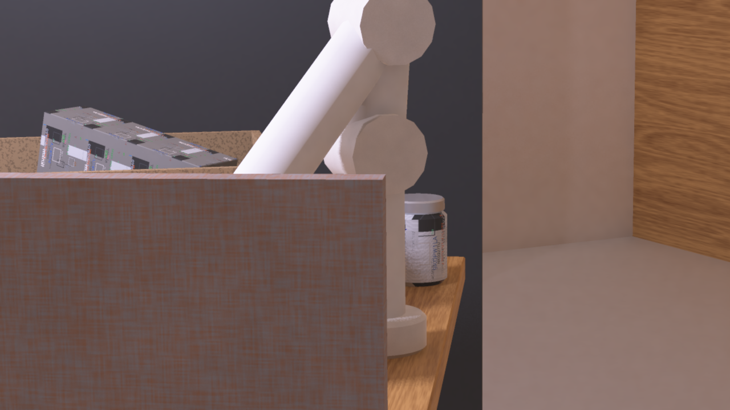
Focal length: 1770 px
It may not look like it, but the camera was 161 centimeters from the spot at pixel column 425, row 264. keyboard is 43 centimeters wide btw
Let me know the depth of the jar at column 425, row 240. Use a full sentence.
In camera coordinates, the jar at column 425, row 240 has a depth of 160.6 centimeters.
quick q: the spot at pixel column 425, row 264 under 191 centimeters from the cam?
Yes
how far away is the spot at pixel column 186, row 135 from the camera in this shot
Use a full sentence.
Seen from the camera, the spot at pixel column 186, row 135 lies at a depth of 164.6 centimeters.
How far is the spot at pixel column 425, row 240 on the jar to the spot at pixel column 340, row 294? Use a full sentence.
From the spot at pixel column 425, row 240 on the jar to the spot at pixel column 340, row 294 it is 83.7 centimeters.
